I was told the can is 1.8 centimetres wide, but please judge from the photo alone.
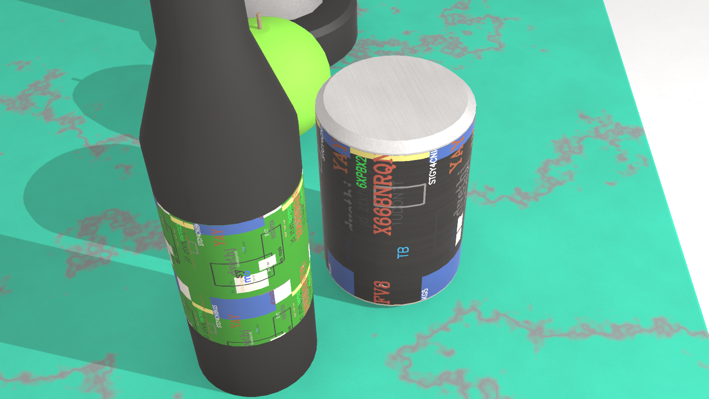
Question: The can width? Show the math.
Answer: Depth ≈ 36.9 cm
Opposite edges: (319, 180), (468, 180)
Apparent size = 468 - 319 = 149 px
Focal length ≈ 780 px
Actual size = depth · apparent size / focal length = 36.9 · 149 / 780 = 7.0 cm
